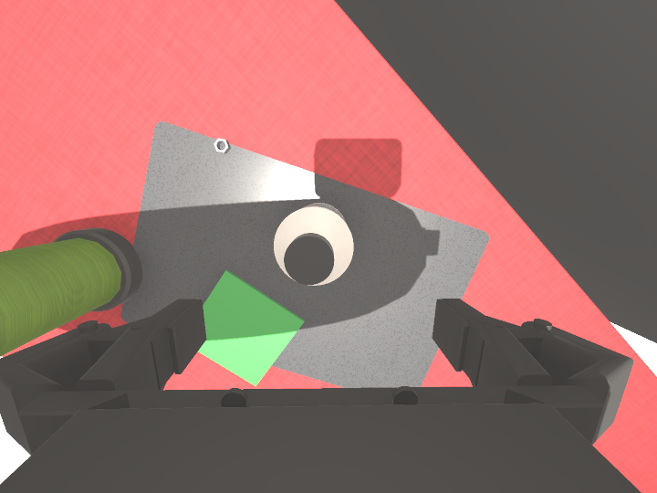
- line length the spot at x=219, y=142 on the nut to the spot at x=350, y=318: 23.4 cm
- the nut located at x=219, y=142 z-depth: 25.9 cm
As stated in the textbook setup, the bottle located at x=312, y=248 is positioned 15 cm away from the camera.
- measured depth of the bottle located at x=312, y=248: 15 cm
